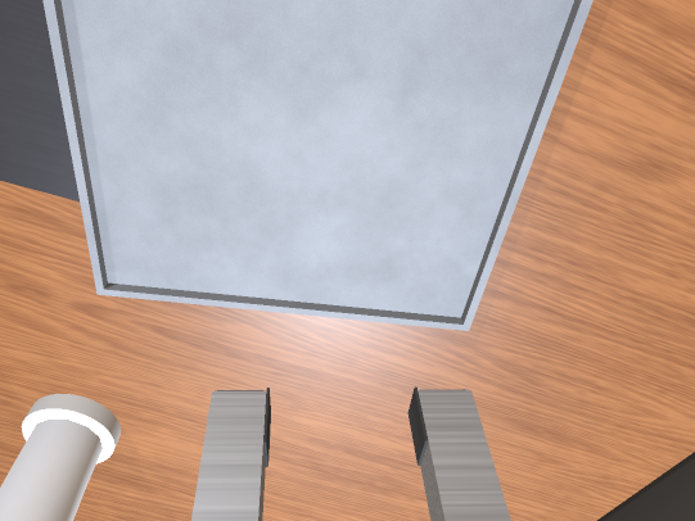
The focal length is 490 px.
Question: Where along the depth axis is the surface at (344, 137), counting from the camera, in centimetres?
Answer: 31.7 cm

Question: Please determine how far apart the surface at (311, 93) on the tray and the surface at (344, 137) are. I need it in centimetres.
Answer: 3.6 cm

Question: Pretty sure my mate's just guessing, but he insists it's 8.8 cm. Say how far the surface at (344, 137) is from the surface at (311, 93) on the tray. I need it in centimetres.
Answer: 3.6 cm

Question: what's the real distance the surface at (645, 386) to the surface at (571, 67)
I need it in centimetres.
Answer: 31.1 cm

